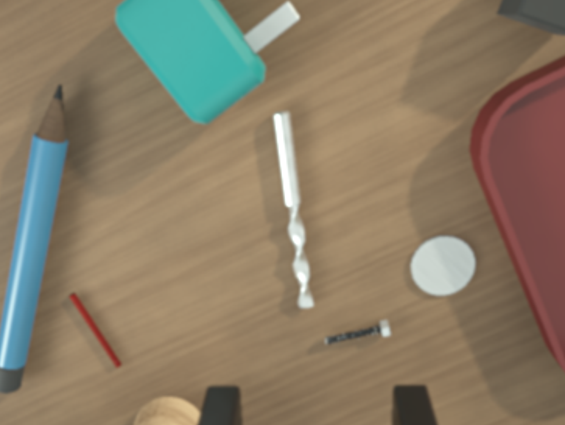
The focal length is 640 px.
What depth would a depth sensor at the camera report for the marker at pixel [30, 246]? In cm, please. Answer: roughly 23.8 cm
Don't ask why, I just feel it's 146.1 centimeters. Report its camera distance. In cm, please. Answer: roughly 23.8 cm
